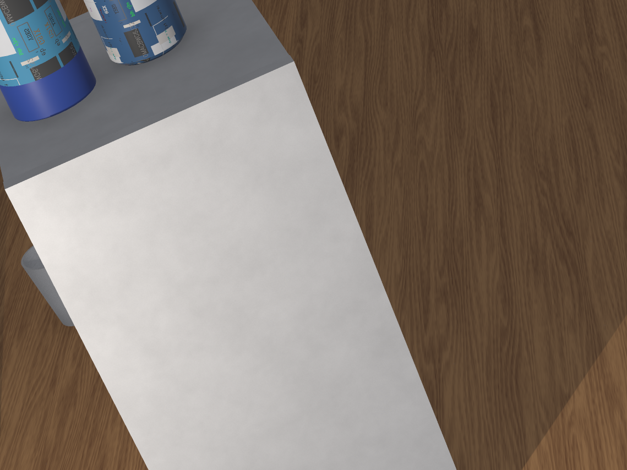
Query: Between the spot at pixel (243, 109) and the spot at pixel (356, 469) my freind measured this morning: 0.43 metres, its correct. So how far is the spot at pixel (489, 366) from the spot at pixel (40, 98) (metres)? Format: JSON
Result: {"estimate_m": 0.72}
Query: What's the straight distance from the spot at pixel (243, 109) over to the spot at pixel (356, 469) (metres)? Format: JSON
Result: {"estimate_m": 0.43}
